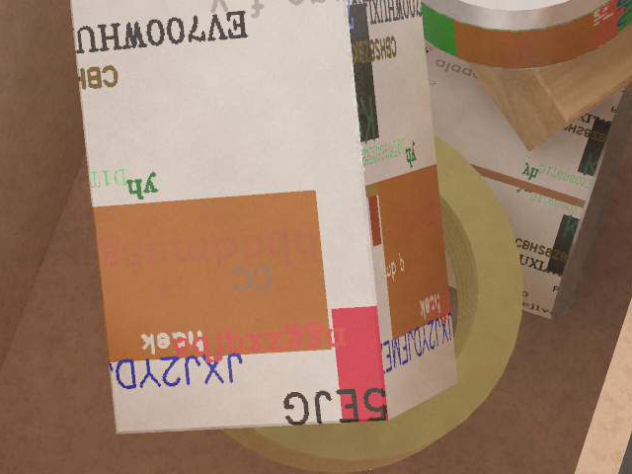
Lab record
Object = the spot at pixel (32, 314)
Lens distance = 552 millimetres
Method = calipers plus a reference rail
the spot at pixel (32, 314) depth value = 552 millimetres.
